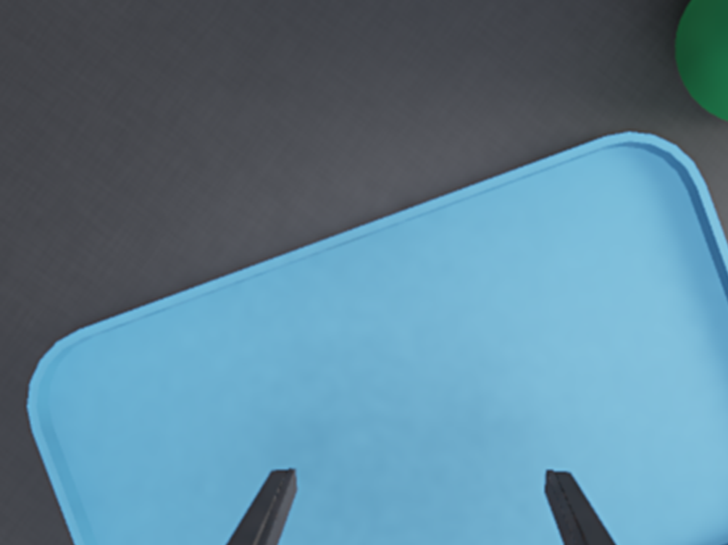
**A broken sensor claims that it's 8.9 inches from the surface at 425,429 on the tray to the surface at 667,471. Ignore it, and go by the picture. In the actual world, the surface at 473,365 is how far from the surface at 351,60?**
about 5.3 inches

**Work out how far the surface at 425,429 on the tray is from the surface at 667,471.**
about 3.9 inches

